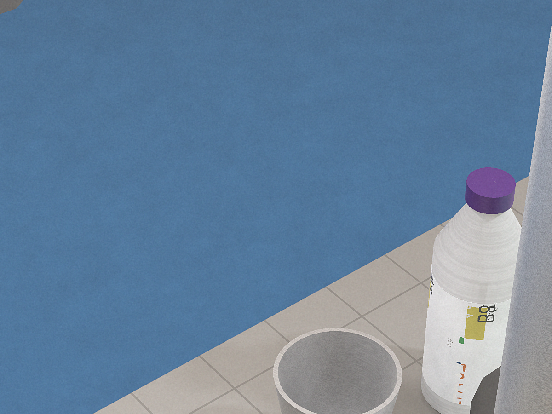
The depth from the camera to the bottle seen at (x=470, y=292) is 96.4 cm.
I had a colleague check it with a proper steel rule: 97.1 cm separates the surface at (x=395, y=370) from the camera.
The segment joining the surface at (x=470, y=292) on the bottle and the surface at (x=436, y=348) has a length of 6.4 cm.
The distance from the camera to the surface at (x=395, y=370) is 97.1 cm.
